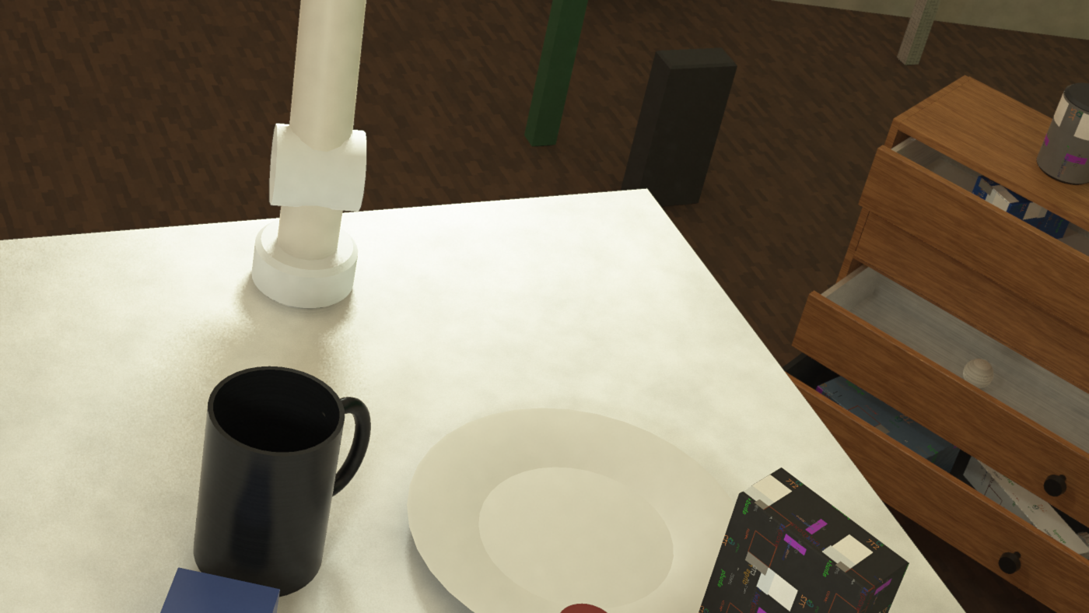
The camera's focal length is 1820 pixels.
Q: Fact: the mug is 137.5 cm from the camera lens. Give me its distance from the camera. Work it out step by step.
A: Depth = 137.5 cm (as stated)
There's nothing to calculate: the depth is 137.5 cm.
